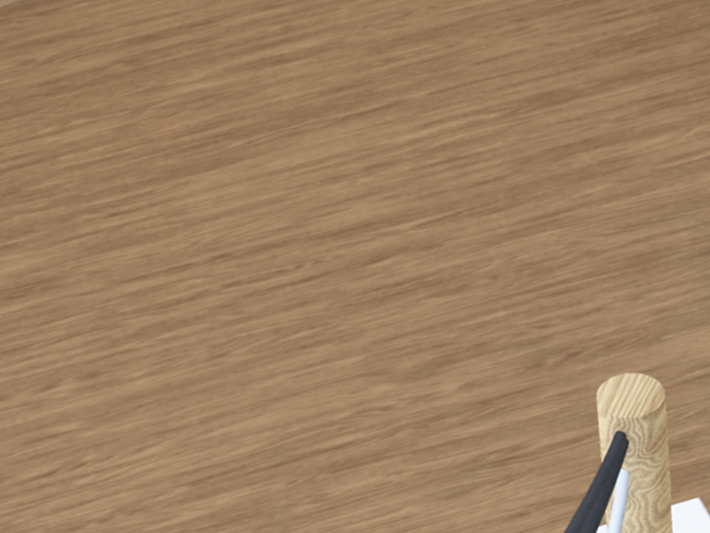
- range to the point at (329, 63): 3.31 m
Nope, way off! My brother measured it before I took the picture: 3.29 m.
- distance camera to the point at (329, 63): 3.29 m
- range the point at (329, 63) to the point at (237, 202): 0.27 m
